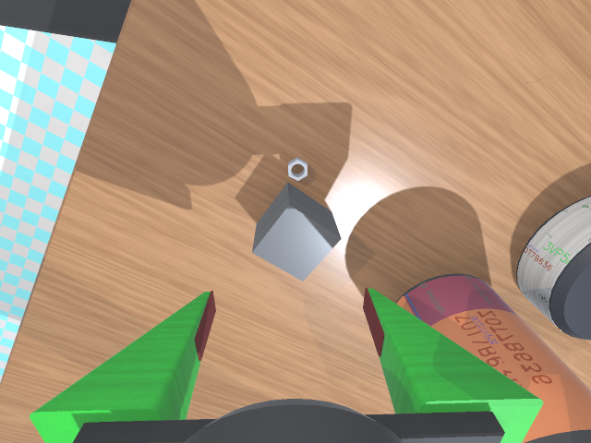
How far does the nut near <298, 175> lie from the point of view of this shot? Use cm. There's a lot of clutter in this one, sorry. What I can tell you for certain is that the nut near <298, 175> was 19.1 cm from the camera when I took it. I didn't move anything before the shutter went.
19.1 cm
